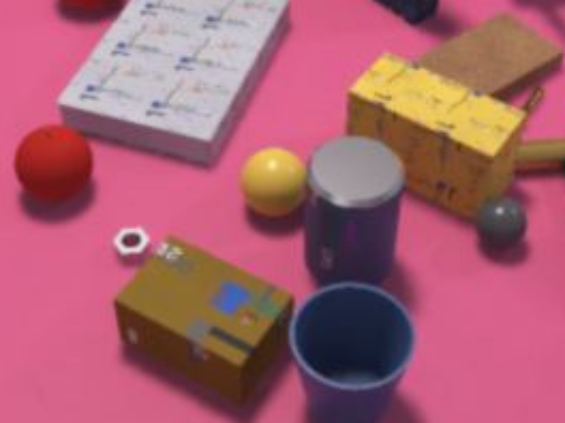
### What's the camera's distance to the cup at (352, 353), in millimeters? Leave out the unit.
797

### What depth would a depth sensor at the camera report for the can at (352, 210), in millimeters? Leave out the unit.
771

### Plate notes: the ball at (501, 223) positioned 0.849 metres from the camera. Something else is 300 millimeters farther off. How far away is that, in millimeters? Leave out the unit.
1149

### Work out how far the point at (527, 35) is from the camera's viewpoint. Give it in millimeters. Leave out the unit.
1030

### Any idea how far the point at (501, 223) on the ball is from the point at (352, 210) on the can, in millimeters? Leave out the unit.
148

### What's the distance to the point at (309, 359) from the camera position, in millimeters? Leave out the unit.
776

